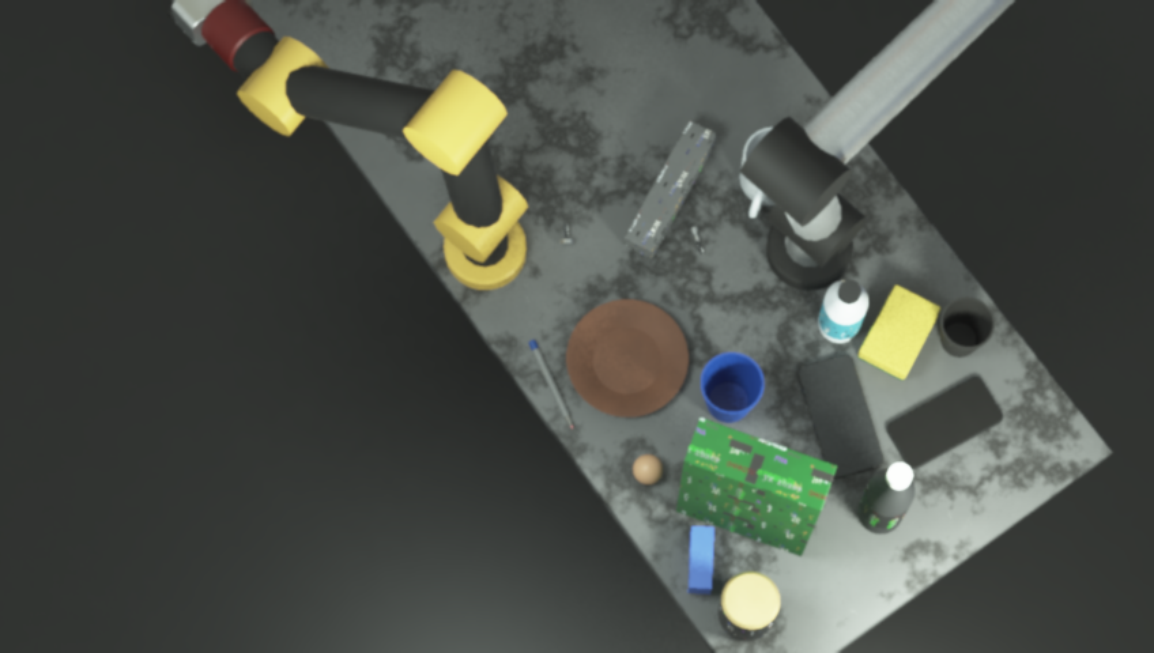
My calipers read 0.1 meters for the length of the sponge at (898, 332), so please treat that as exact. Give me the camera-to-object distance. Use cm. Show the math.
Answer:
Real size = 10.0 cm (from the question)
Edges: (880, 368), (917, 297)
Apparent size = √((917 − 880)² + (368 − 297)²) = 80 px
Focal length ≈ 2580 px
Depth = focal length × real size / apparent size = 2580 × 10.0 / 80 = 322.5 cm
